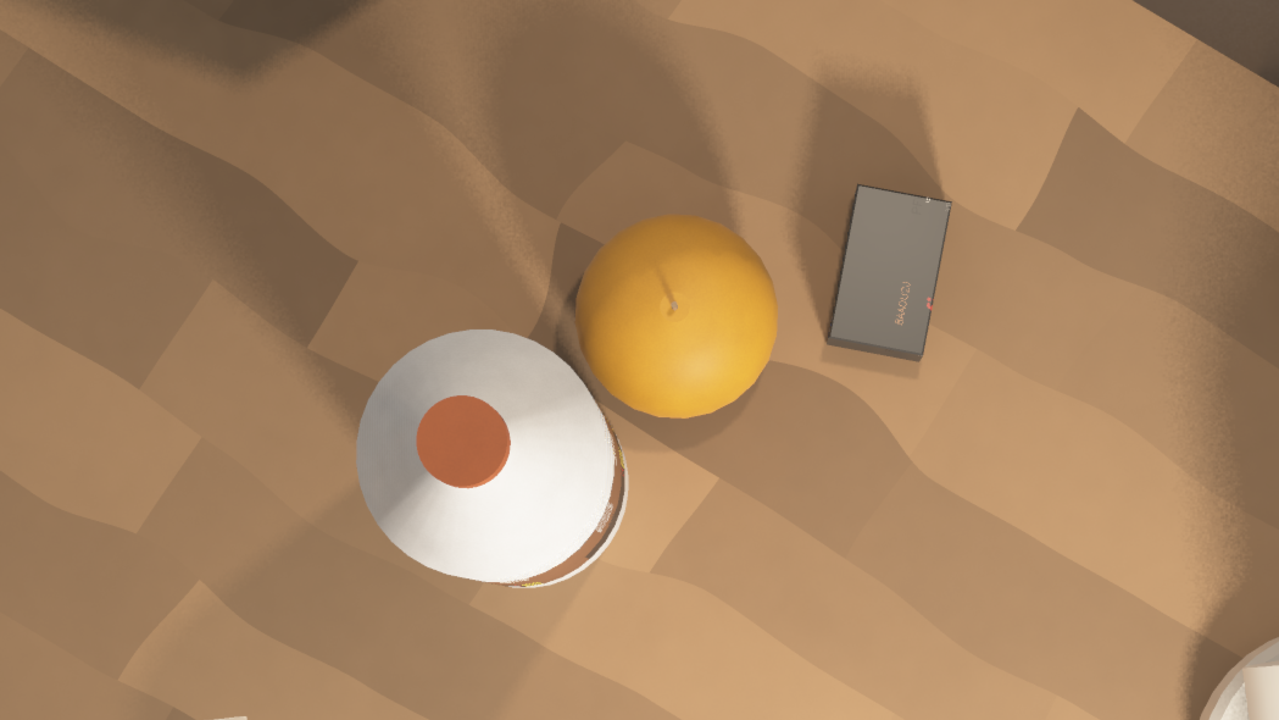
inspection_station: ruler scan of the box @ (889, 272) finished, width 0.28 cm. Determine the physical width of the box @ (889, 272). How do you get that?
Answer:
0.28 cm can't be right, so I'll go by the picture.
Depth ≈ 137.3 cm
Endpoints: (841, 264), (936, 282)
Size in pixels = √((936 - 841)² + (282 - 264)²) = 97 px
Focal length ≈ 3330 px
Real size = depth · size in pixels / focal length = 137.3 · 97 / 3330 = 4.0 cm
